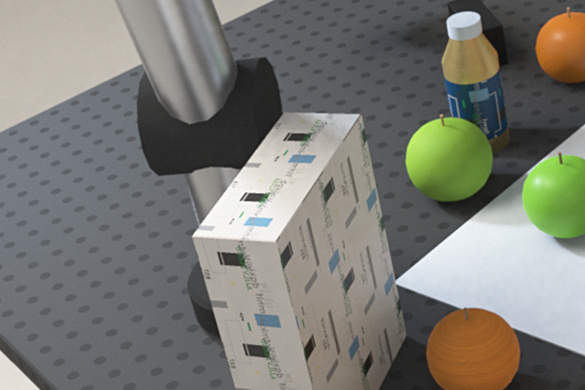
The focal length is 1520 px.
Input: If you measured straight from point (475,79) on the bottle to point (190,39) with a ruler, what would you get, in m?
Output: My estimate is 0.36 m.
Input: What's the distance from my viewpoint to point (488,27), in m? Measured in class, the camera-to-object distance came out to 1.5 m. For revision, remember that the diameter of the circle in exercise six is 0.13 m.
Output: The depth is 1.5 m.
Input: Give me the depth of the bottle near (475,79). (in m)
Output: It's 1.35 m away.
